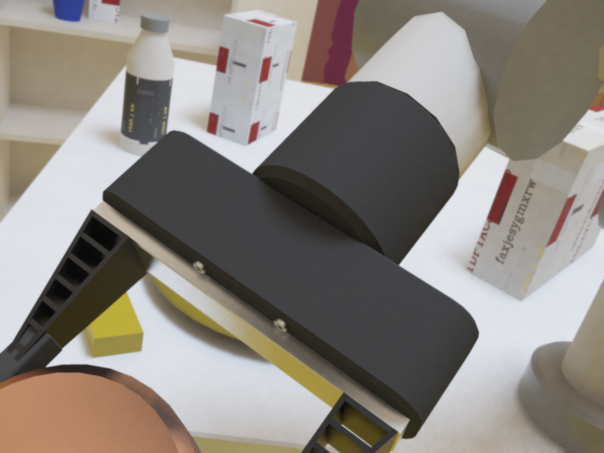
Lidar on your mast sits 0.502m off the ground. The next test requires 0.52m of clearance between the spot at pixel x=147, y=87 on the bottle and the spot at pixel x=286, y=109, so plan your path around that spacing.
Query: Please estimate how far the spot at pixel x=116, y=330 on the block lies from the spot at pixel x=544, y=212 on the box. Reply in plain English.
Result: About 0.389m, straight-line.
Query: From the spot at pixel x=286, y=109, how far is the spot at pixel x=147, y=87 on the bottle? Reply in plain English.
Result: I'd say 0.344m.
